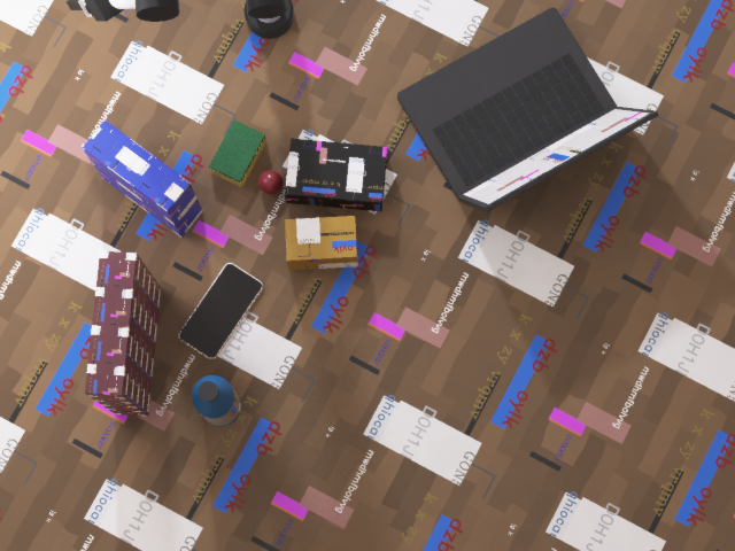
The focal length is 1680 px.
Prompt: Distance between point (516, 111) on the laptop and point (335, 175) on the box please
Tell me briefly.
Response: Around 0.32 meters, point to point.

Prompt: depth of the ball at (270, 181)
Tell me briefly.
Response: Looks like 2.73 meters.

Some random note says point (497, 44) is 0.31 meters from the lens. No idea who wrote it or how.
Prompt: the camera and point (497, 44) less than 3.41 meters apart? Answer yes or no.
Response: yes

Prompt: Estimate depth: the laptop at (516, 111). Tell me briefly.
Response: Approximately 2.77 meters.

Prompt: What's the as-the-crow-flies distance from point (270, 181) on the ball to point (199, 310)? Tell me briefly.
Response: 0.24 meters or so.

